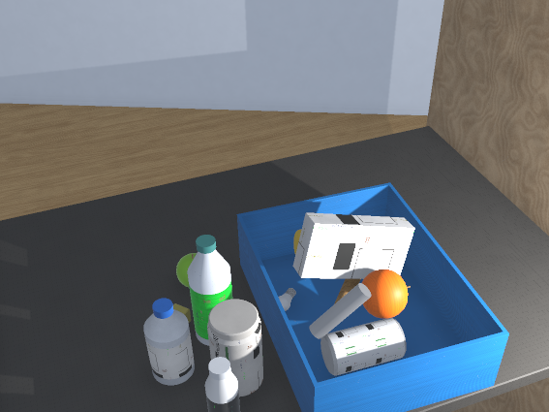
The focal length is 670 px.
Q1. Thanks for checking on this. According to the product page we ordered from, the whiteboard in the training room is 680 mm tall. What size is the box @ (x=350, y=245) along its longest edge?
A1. 185 mm

